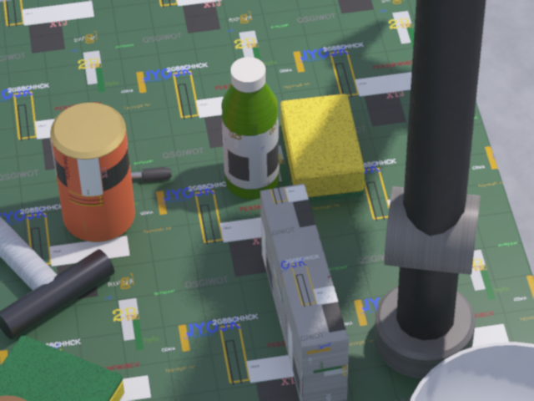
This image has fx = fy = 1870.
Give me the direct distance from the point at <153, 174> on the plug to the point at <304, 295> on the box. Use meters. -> 0.26 meters.
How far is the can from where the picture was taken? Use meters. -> 1.62 meters.
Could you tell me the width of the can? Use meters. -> 0.06 meters.
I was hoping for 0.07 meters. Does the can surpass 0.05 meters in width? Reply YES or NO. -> YES.
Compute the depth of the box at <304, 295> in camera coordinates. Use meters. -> 1.55 meters.
